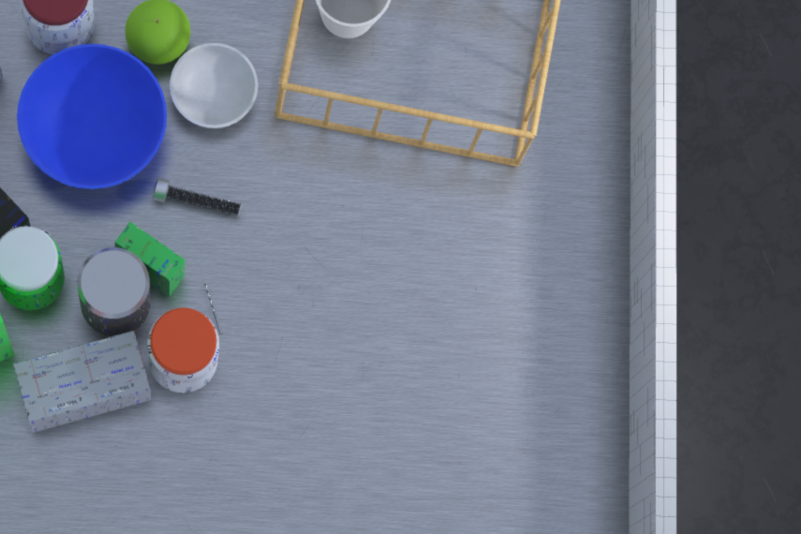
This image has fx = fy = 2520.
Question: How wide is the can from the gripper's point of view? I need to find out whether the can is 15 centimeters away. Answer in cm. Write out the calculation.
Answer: Distance ~ 255.8 cm
Edges: (79, 297), (149, 284)
Size in pixels = sqrt((149 - 79)**2 + (297 - 284)**2) = 71 px
Real size = distance * size in pixels / focal length = 255.8 * 71 / 2520 = 7.2 cm
